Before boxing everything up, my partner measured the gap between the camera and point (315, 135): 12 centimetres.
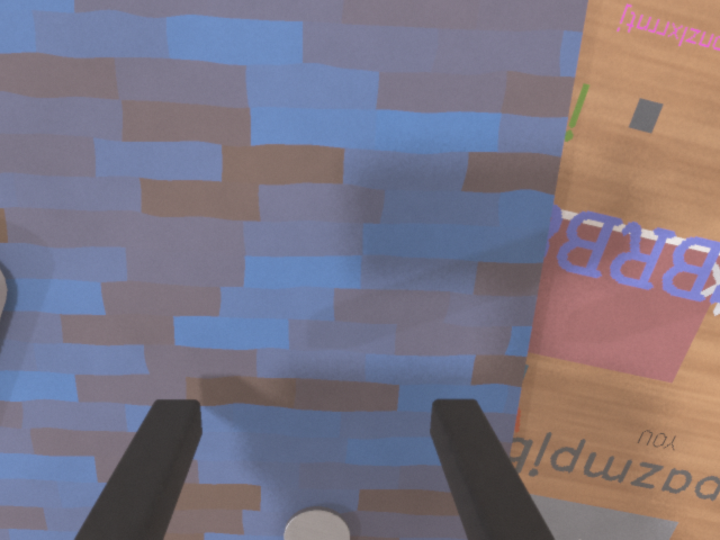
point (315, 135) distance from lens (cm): 12
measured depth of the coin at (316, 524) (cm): 15.2
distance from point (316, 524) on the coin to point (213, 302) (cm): 7.7
